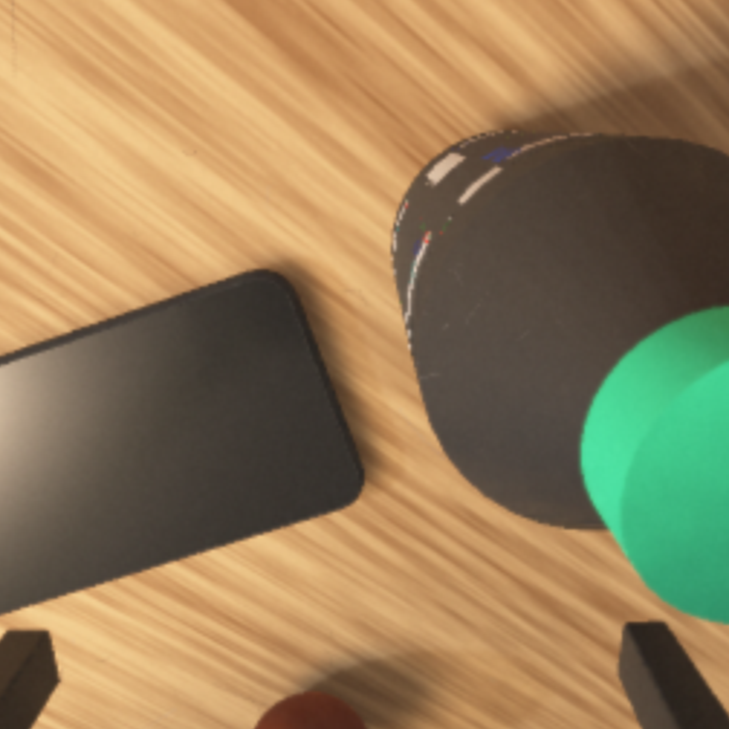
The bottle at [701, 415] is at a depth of 6.4 cm.
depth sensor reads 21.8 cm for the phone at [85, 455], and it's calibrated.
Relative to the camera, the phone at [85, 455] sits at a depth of 21.8 cm.
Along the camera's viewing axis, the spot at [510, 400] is 9.3 cm out.
